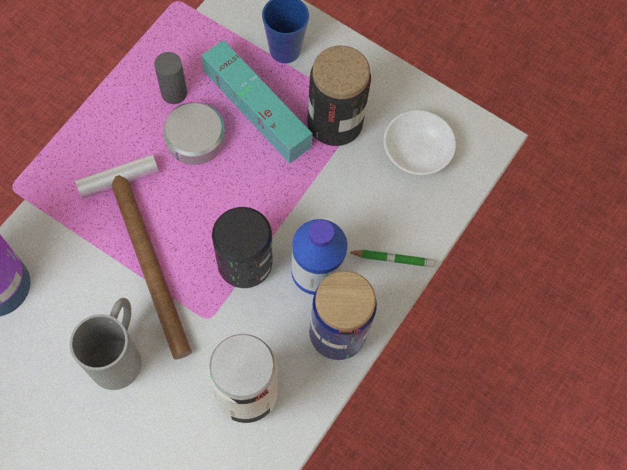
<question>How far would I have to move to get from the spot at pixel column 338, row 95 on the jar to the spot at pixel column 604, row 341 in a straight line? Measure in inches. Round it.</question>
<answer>In the real scene, the spot at pixel column 338, row 95 on the jar and the spot at pixel column 604, row 341 are separated by 46 inches, point to point.</answer>
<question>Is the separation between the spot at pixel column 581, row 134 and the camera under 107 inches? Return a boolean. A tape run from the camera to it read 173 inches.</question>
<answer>false</answer>
